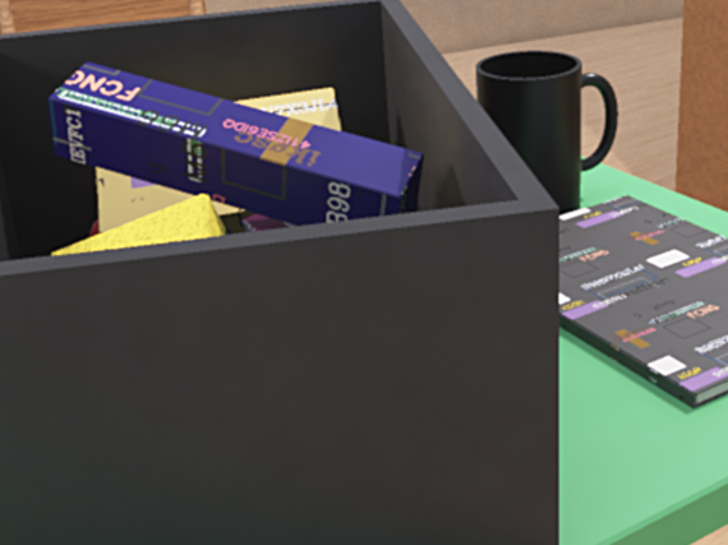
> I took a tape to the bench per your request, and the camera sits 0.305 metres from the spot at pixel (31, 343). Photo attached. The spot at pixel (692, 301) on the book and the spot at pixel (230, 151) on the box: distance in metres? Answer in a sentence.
As the crow flies, the spot at pixel (692, 301) on the book to the spot at pixel (230, 151) on the box is 0.219 metres.
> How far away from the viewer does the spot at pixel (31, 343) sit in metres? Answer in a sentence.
Seen from the camera, the spot at pixel (31, 343) lies at a depth of 0.305 metres.
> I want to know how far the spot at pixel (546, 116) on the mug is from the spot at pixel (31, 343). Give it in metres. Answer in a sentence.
The distance from the spot at pixel (546, 116) on the mug to the spot at pixel (31, 343) is 0.332 metres.
